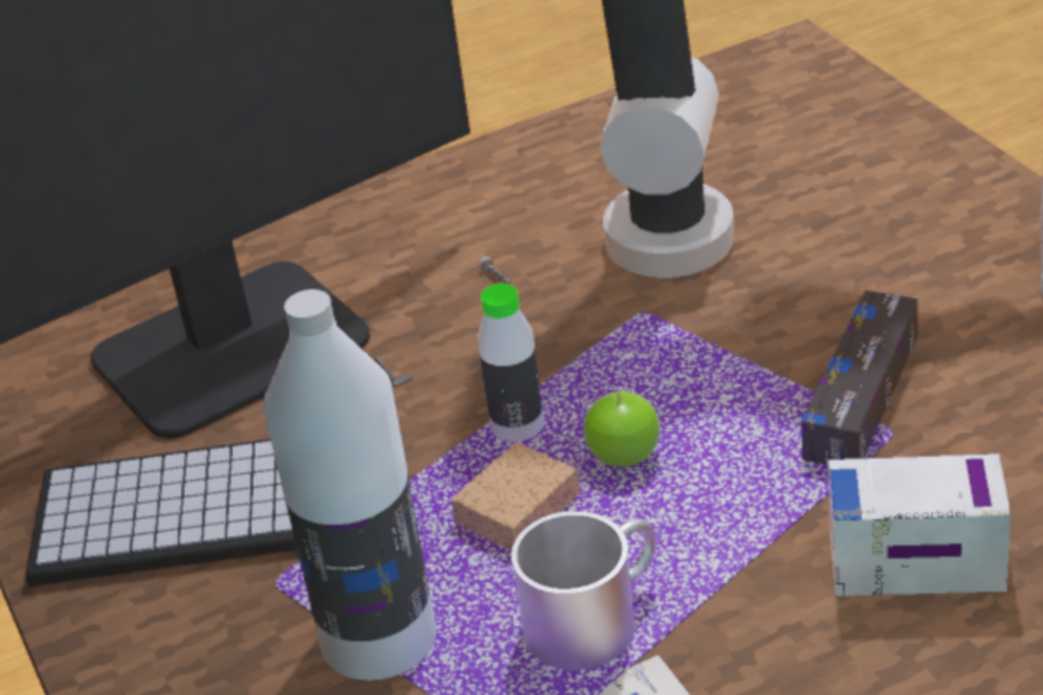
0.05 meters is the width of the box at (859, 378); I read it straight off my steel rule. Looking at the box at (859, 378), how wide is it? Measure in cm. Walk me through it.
True span ≈ 5.0 cm (as stated)
There's nothing to calculate: the width is 5.0 cm.
